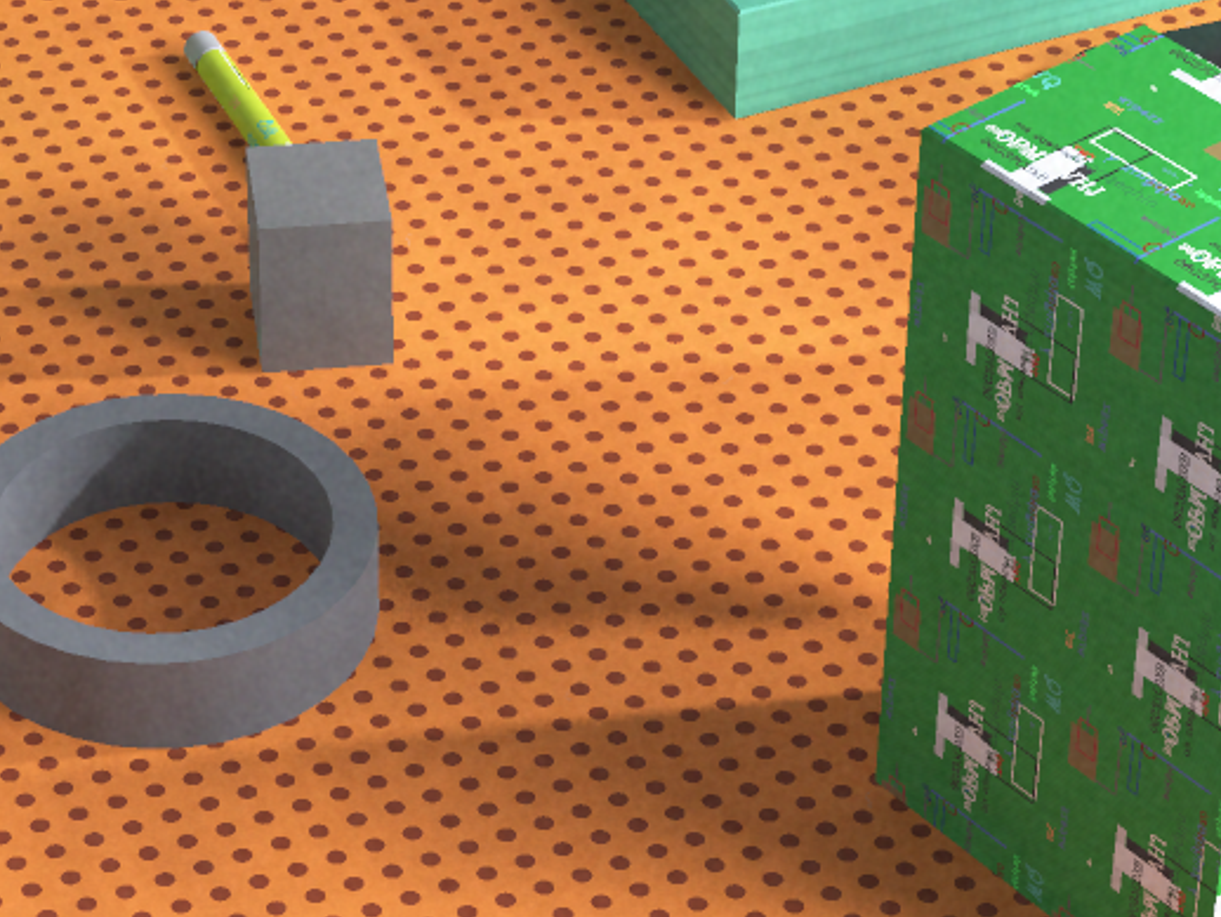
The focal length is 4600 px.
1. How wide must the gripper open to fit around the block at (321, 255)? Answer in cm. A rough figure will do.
approximately 3 centimetres
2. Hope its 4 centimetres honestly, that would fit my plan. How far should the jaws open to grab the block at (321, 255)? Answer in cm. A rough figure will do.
approximately 3 centimetres
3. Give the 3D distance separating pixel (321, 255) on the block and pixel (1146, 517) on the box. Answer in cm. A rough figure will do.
approximately 27 centimetres
